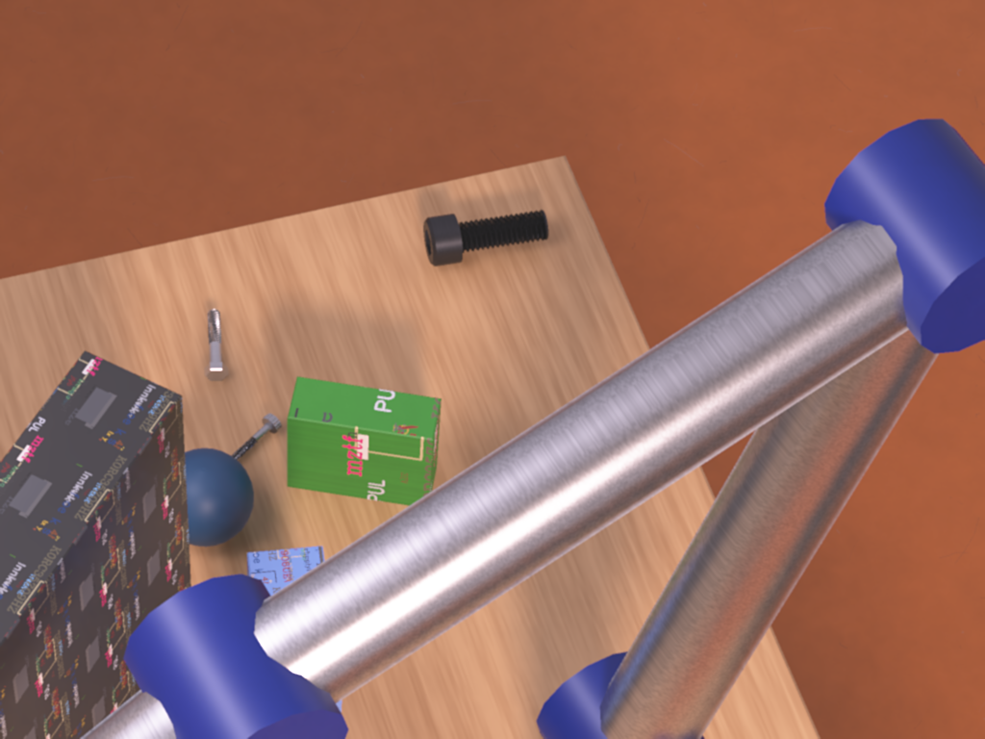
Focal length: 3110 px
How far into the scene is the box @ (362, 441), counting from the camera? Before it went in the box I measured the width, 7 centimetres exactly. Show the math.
True size ~ 7.0 cm (given)
Opposite edges: (287, 430), (436, 453)
Size in pixels = sqrt((436 - 287)**2 + (453 - 430)**2) = 151 px
Distance from the camera = focal length * true size / size in pixels = 3110 * 7.0 / 151 = 144.2 cm
